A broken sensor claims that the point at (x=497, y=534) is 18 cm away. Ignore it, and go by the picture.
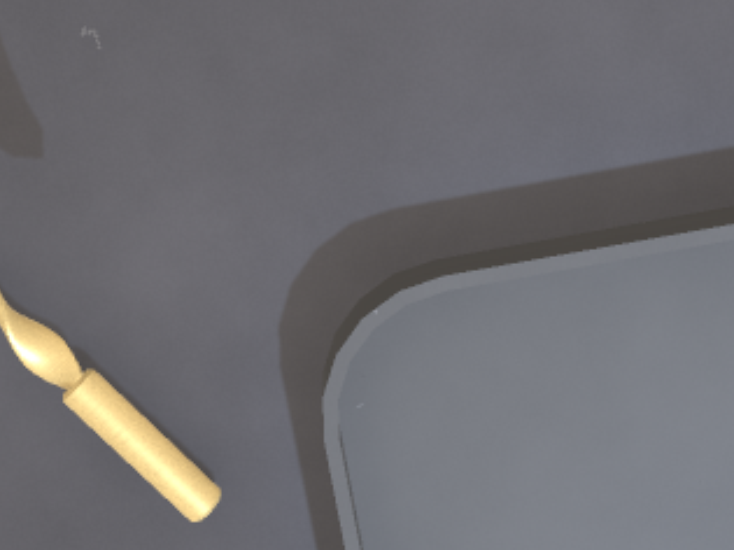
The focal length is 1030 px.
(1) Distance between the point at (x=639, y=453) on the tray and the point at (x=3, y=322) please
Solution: 14.7 cm
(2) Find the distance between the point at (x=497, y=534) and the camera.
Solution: 24.6 cm
